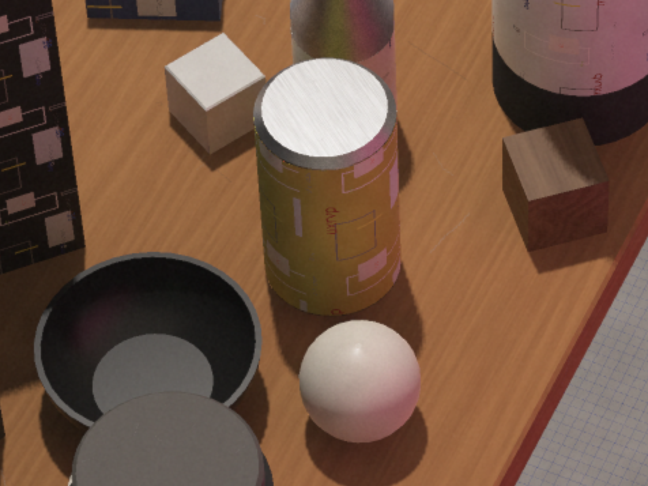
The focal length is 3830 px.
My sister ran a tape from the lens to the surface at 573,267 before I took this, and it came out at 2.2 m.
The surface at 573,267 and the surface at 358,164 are 0.2 m apart.
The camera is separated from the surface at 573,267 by 2.2 m.
